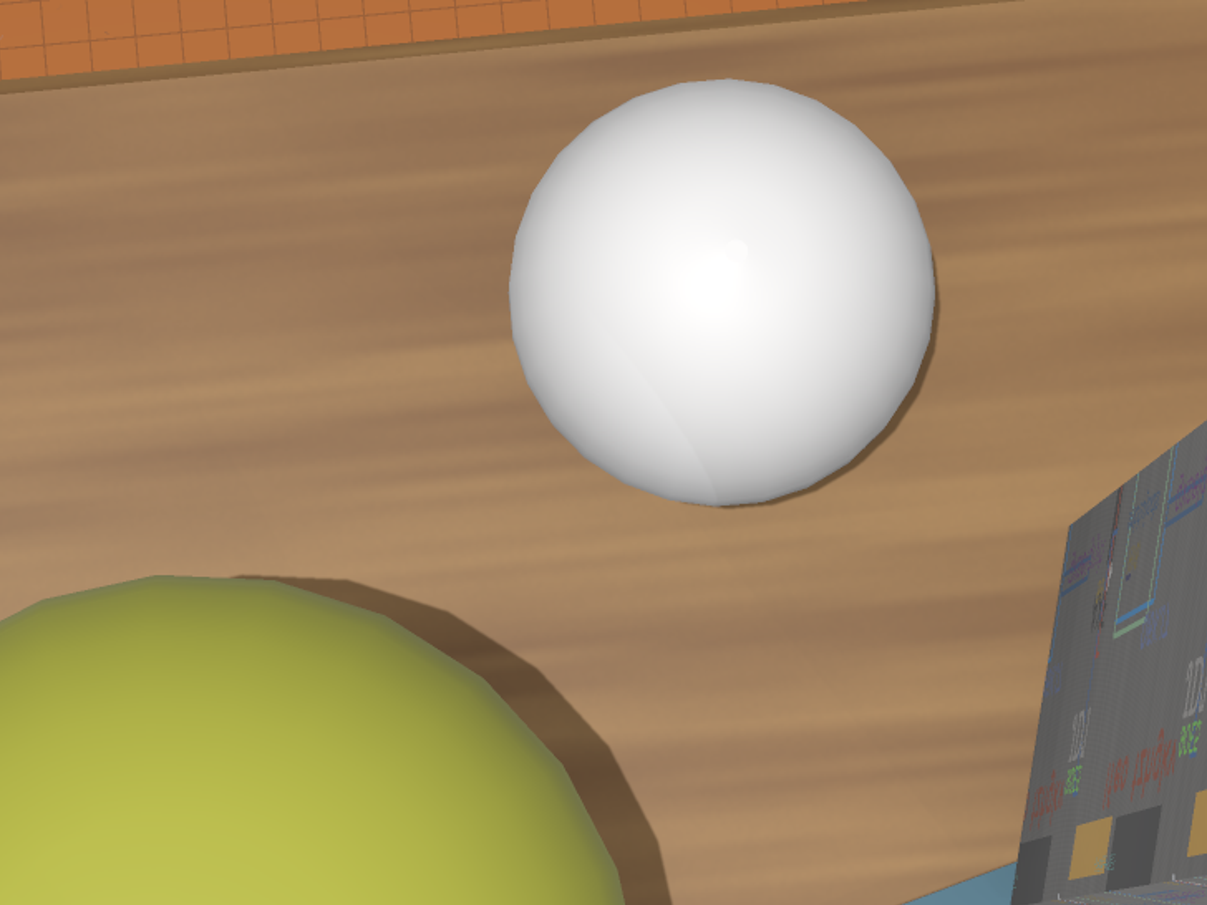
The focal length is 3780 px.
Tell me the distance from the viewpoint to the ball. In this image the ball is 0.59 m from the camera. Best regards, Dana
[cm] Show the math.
Distance from the camera = 59.0 cm (your figure)
There's nothing to calculate: the depth is 59.0 cm.
